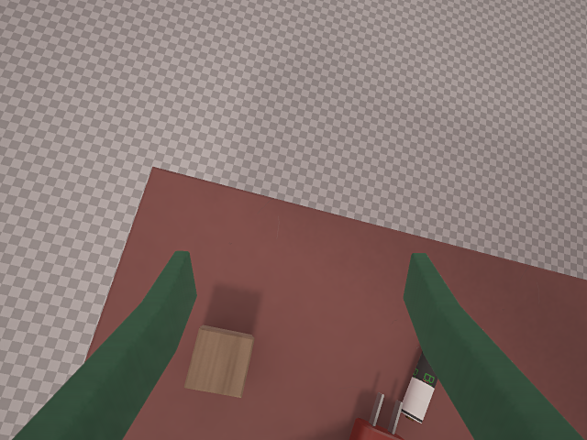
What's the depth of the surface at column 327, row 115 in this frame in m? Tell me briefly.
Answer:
Close to 1.263 m.
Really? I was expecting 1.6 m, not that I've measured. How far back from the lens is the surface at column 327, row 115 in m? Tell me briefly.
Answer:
Approximately 1.263 m.
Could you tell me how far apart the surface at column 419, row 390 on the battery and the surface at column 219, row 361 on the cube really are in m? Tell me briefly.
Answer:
Approximately 0.125 m.
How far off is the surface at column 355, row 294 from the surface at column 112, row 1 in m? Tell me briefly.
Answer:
Straight line: 1.42 m.
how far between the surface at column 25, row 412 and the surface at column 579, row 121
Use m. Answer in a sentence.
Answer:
That's roughly 2.118 m.
